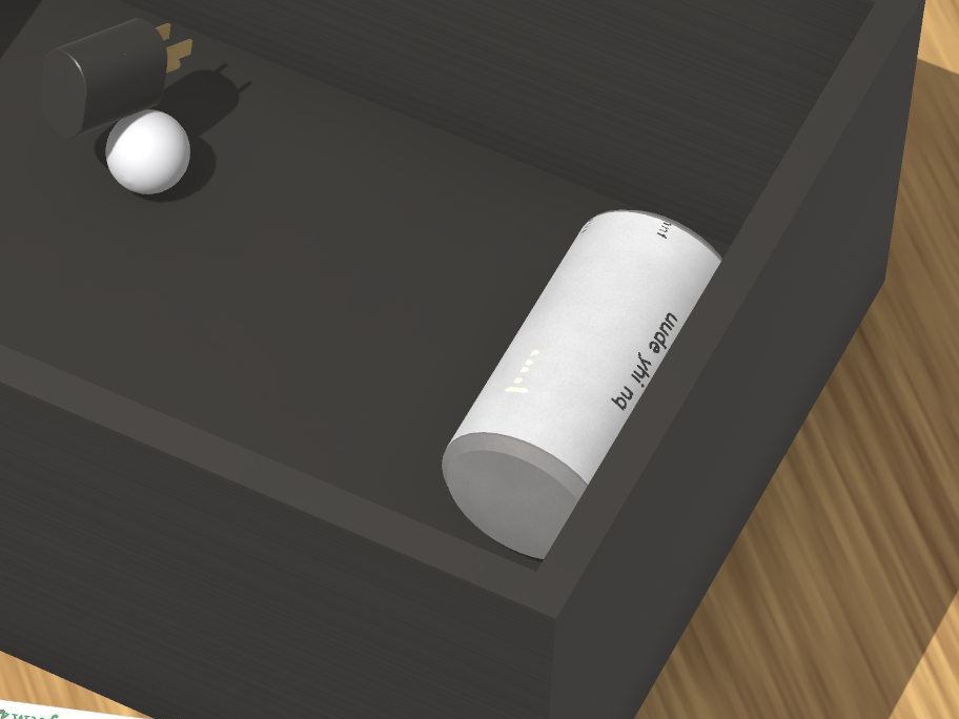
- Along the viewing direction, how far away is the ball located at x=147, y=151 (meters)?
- around 2.05m
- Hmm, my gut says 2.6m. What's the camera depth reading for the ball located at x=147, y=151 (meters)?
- around 2.05m
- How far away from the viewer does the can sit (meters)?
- around 1.94m
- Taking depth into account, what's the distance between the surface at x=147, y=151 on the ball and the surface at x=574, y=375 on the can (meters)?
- around 0.21m
